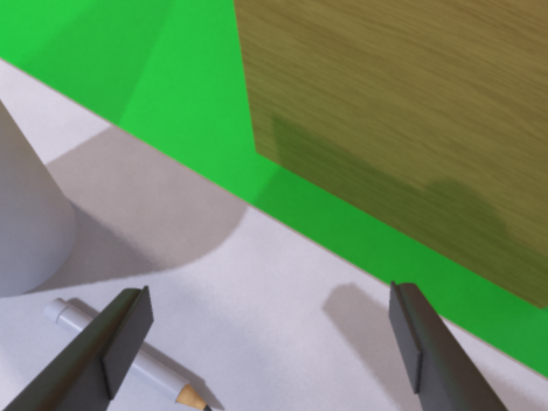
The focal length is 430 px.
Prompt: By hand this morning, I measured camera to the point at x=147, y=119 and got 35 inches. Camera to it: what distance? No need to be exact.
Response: 35 inches

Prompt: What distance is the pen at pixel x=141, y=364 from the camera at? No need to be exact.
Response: about 6 inches

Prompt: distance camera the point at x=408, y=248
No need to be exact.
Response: about 30 inches

